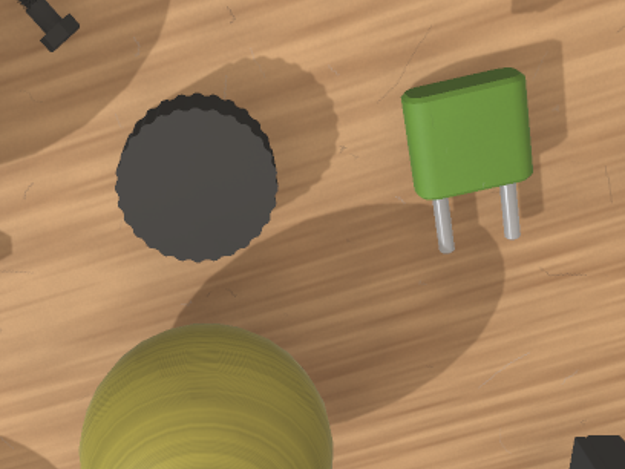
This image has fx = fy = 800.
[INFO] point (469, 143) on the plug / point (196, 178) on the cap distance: 7.3 cm.
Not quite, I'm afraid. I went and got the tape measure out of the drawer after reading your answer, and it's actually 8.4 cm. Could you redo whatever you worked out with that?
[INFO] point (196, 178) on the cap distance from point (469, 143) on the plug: 8.4 cm.
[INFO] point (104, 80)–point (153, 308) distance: 8.2 cm.
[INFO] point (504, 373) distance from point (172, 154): 15.2 cm.
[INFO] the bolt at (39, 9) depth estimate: 22.8 cm.
